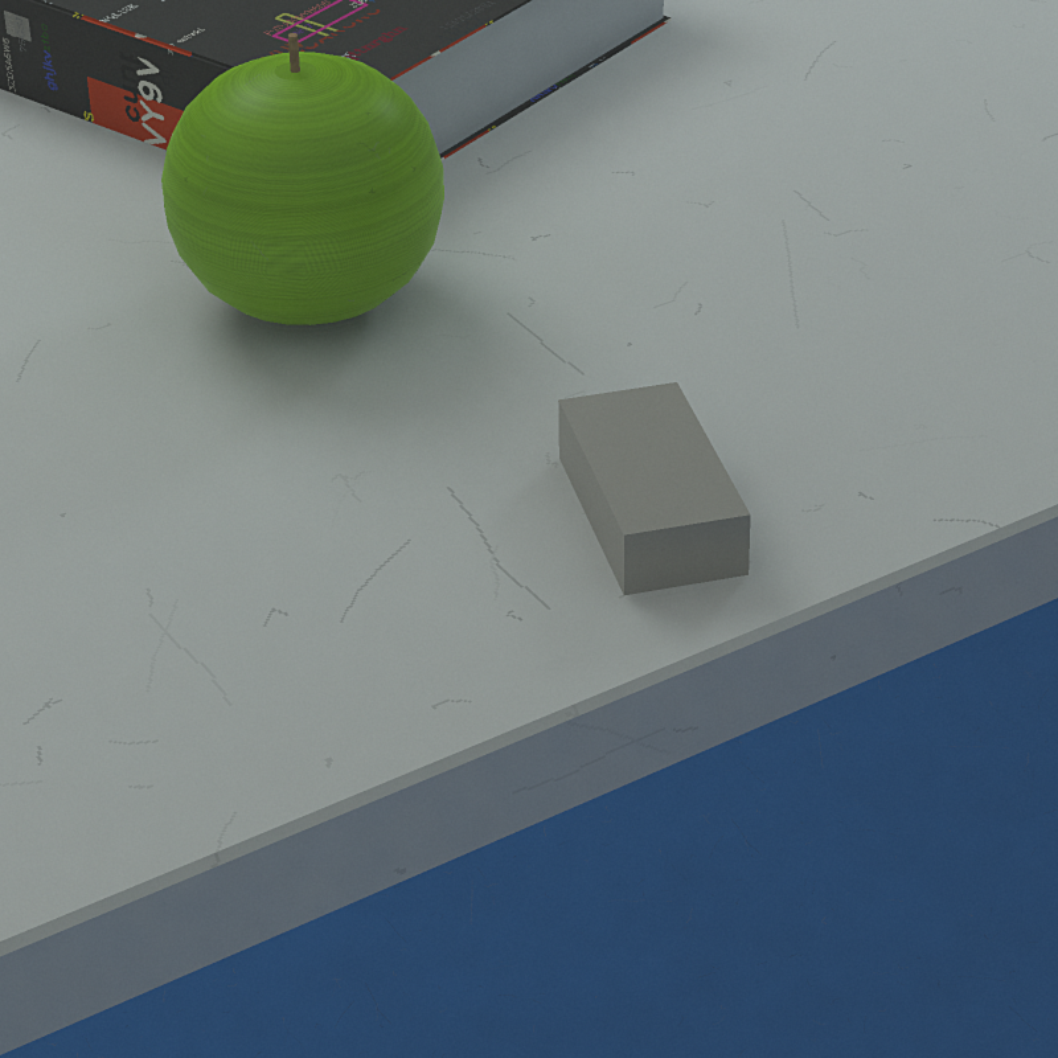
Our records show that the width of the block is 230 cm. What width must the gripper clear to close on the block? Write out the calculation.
230 cm can't be right, so I'll go by the picture.
Depth ≈ 69.0 cm
Edge pixels: (587, 518), (717, 456)
Apparent size = √((717 - 587)² + (518 - 456)²) = 144 px
Focal length ≈ 2870 px
True size = depth × apparent size / focal length = 69.0 × 144 / 2870 = 3.5 cm
